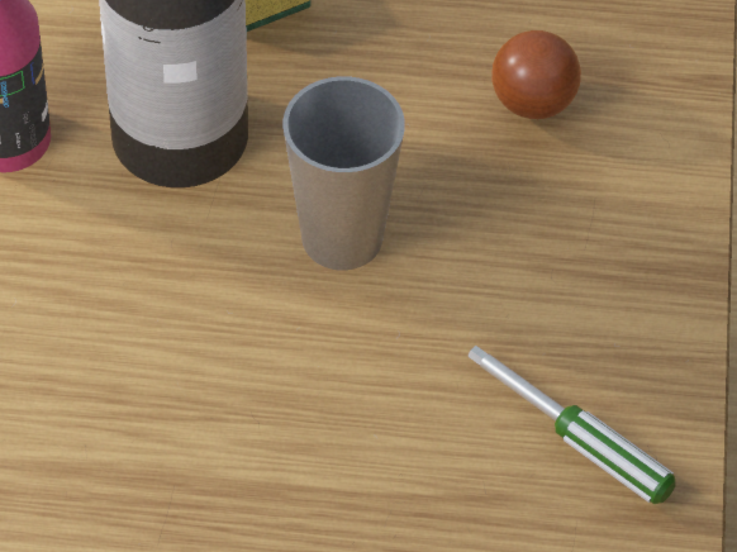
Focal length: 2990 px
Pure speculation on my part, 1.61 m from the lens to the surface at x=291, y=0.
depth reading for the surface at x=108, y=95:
1.86 m
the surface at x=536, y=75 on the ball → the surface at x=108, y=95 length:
0.27 m
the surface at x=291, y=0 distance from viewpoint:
1.96 m
